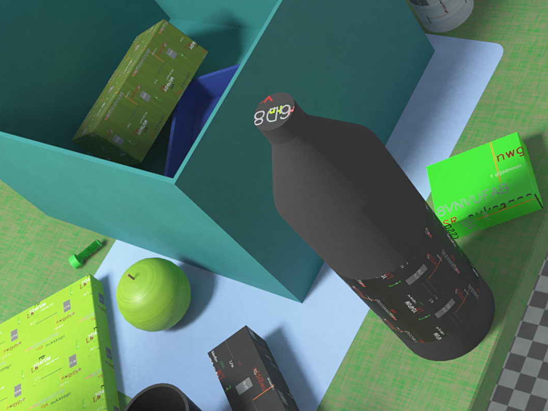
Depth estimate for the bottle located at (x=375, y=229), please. 706 millimetres
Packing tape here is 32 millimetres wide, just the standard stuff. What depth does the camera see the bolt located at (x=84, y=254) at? 1139 millimetres
